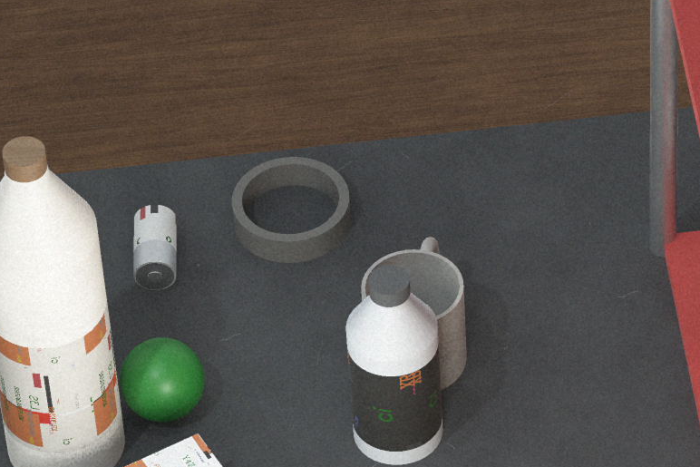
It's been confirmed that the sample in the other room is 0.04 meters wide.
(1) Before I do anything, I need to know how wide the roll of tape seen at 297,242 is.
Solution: 0.09 meters
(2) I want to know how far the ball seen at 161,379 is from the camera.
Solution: 3.28 meters
